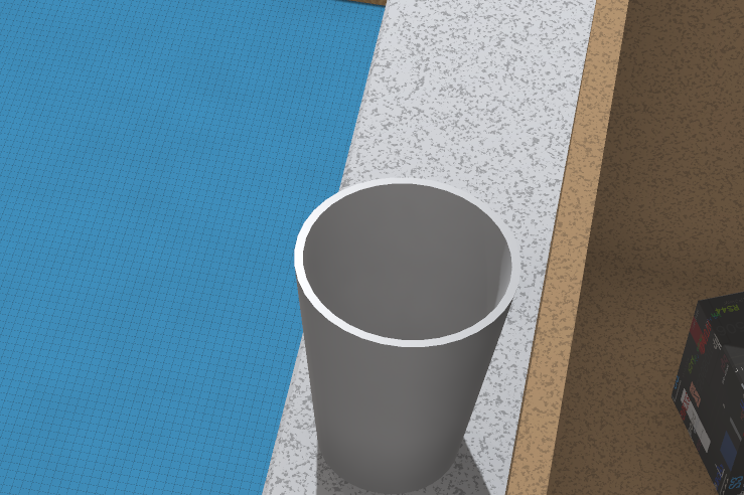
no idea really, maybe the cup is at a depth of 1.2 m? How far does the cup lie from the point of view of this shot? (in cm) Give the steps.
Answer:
Real span: about 7.2 cm
Edges: (299, 298), (489, 367)
Apparent span = sqrt((489 - 299)^2 + (367 - 298)^2) = 202 px
Focal length: about 2080 px
Depth = focal length * real span / apparent span = 2080 * 7.2 / 202 = 74.1 cm
